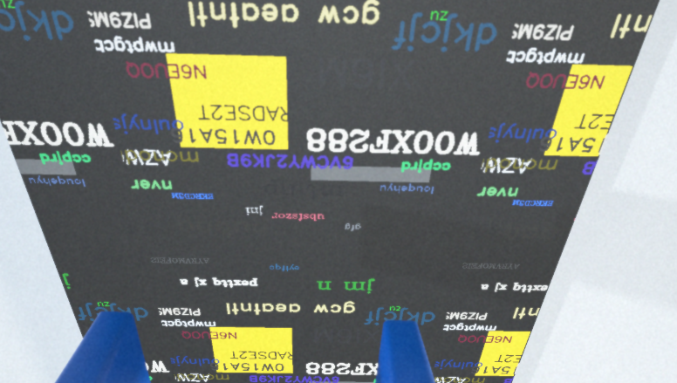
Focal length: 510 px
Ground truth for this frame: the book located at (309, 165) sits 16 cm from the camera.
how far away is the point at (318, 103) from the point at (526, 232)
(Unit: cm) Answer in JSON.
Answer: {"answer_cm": 8.6}
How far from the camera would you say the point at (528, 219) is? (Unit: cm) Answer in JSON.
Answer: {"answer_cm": 17.4}
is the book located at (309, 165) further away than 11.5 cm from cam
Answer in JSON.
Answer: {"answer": true}
